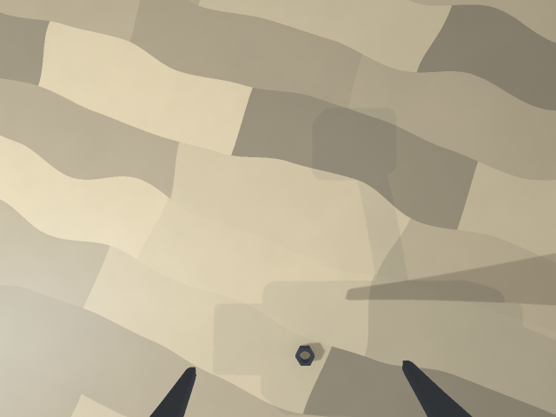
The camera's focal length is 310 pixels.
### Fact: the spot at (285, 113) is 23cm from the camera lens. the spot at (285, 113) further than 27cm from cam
No

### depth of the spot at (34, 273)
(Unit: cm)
23cm

